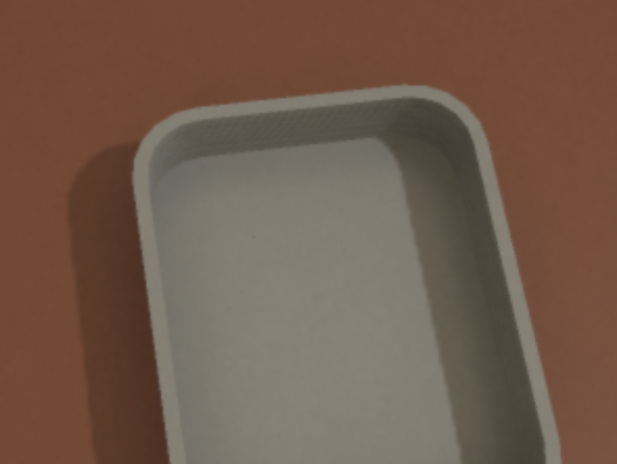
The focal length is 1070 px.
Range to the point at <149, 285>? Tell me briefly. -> It's about 283 mm away.
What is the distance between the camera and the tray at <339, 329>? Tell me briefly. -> Its depth is about 305 mm.
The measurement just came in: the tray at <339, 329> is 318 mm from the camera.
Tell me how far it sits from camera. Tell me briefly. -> From what you told me, 318 mm.
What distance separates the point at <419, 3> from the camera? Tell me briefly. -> Depth: 372 mm.
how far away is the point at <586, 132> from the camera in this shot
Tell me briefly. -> 357 mm.
